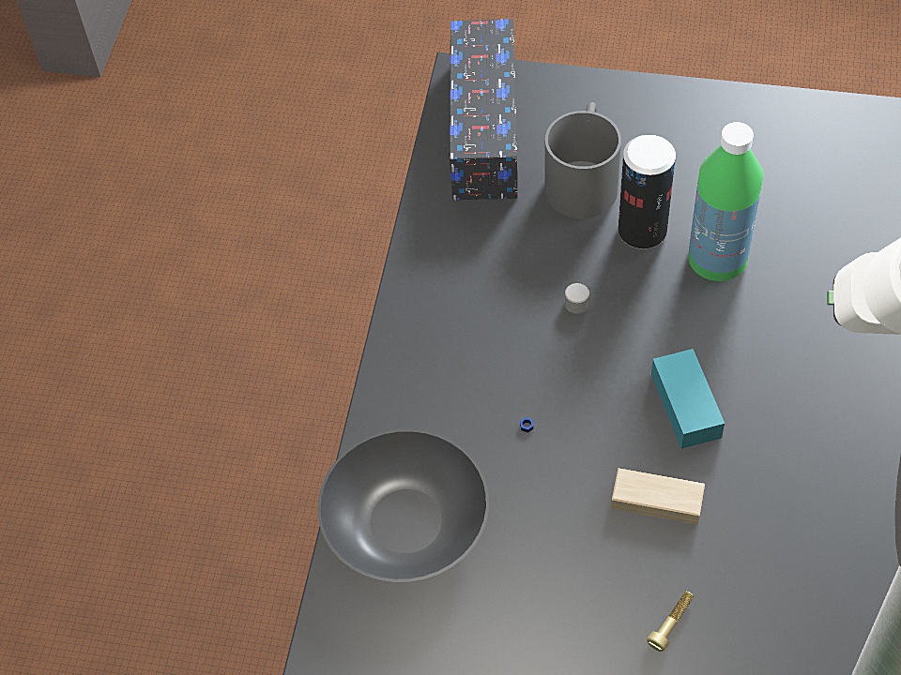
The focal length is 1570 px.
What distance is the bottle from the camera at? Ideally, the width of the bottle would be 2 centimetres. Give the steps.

True span ≈ 6.3 cm
Opposite edges: (695, 197), (757, 205)
Span in the image = sqrt((757 - 695)^2 + (205 - 197)^2) = 63 px
Distance = focal length * true span / span in the image = 1570 * 6.3 / 63 = 157.0 cm
